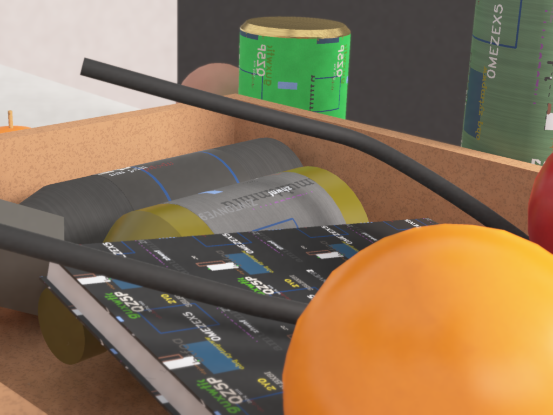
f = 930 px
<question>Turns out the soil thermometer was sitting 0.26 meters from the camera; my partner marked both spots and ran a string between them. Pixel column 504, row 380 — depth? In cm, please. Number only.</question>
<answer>16.8</answer>
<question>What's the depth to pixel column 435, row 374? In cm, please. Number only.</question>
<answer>17</answer>
